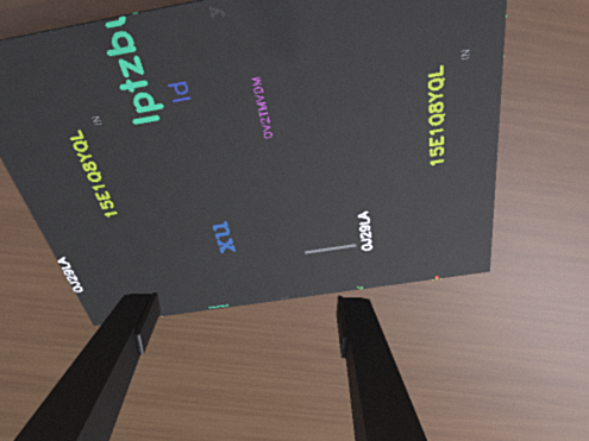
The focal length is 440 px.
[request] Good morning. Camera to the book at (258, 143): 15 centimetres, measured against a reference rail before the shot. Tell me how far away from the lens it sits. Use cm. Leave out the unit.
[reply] 15
